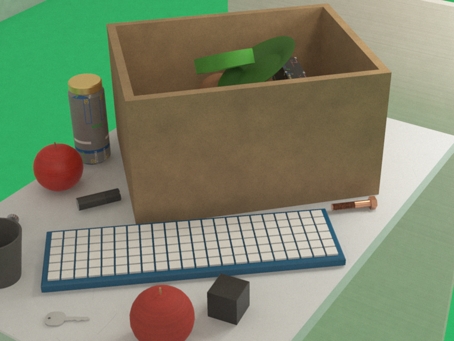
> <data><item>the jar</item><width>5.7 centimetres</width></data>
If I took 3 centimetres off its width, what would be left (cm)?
2.7 centimetres
